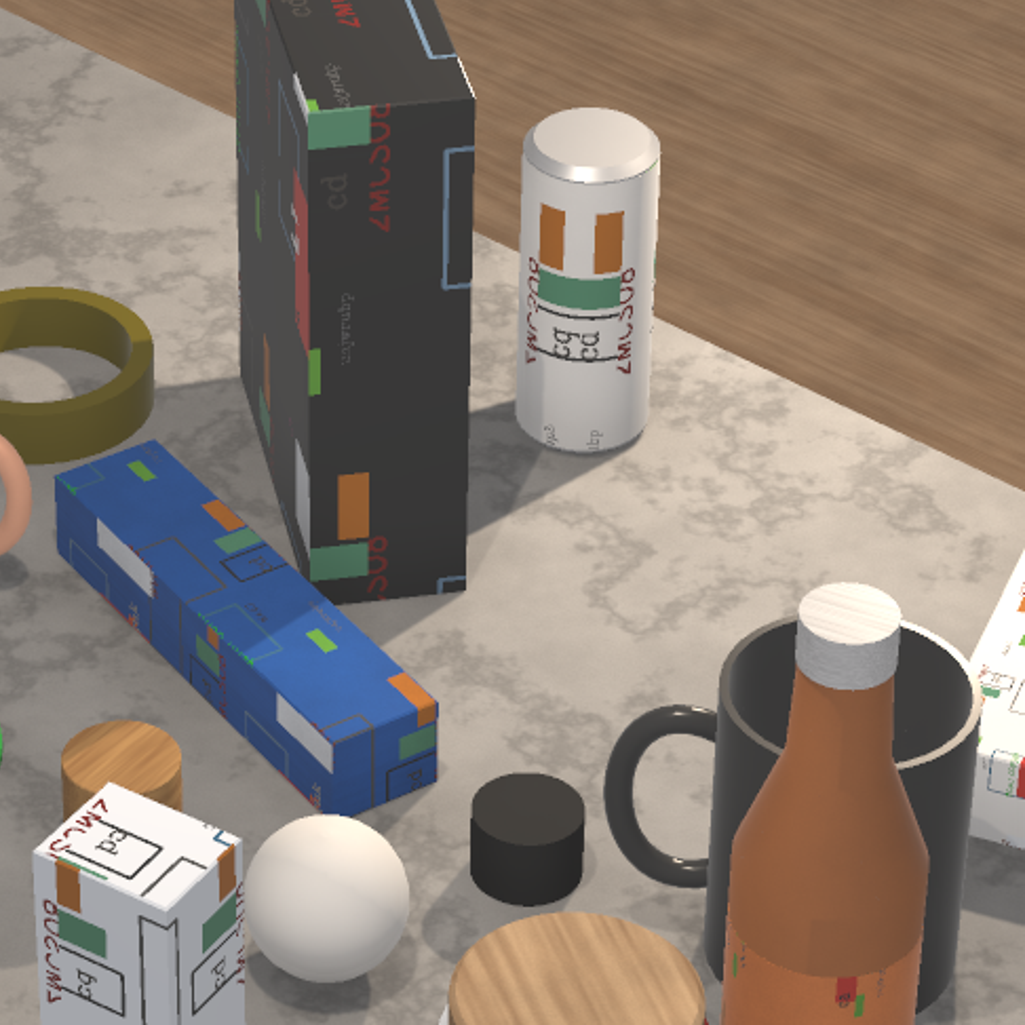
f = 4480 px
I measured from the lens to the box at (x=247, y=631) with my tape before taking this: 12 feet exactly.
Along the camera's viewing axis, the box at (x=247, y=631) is 12 feet out.
